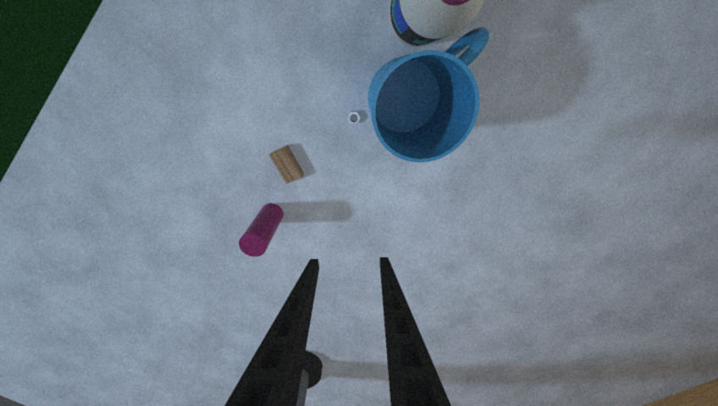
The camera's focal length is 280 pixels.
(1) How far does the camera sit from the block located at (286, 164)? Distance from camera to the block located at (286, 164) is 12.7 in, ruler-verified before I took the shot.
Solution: 12.7 in.
